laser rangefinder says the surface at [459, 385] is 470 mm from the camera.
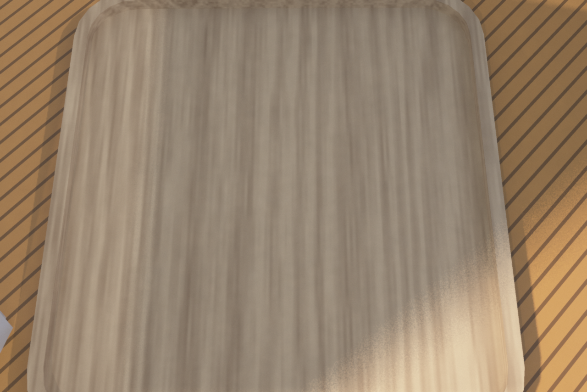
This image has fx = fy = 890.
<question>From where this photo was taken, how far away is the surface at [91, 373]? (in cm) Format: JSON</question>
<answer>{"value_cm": 47.4}</answer>
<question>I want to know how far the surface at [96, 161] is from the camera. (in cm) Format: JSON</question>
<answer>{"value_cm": 53.5}</answer>
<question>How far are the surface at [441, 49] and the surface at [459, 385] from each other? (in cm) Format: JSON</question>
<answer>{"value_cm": 21.8}</answer>
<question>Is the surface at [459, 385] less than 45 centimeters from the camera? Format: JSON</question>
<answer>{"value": false}</answer>
